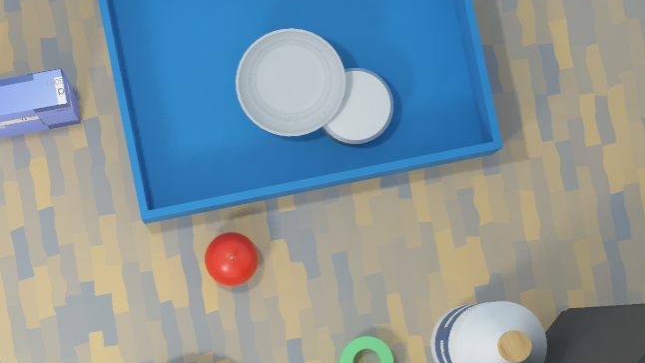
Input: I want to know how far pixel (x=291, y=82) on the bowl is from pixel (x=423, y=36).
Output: ~0.17 m
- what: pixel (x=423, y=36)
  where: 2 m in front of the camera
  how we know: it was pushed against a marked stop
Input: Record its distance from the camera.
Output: 2 m
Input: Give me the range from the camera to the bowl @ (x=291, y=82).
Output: ~1.95 m
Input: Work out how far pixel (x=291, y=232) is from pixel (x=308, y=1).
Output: ~0.26 m
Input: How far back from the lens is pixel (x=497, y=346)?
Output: ~1.68 m
